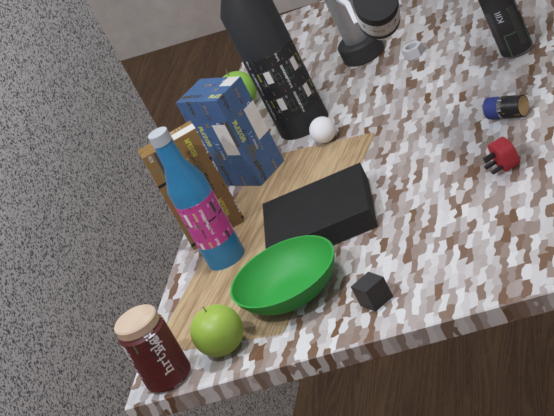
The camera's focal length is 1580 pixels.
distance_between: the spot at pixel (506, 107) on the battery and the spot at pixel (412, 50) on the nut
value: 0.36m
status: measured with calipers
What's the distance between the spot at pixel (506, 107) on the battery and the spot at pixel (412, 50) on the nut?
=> 0.36m
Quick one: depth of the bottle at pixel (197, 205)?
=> about 2.29m
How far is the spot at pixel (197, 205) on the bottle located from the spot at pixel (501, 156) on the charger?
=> about 0.44m
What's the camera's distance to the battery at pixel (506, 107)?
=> about 2.32m
